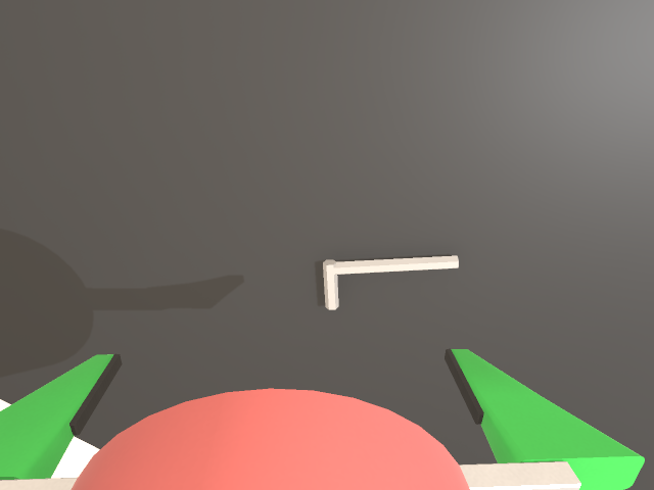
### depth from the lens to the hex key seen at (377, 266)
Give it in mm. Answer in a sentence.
It's roughly 207 mm from the lens.

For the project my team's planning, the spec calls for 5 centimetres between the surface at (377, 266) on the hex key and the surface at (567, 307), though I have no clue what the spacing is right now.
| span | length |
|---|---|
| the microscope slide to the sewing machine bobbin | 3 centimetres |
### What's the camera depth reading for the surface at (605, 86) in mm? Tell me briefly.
About 180 mm.

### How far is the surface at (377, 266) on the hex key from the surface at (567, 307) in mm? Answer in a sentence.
I get 114 mm.

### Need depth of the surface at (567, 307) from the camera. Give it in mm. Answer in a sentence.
The surface at (567, 307) sits about 226 mm away.

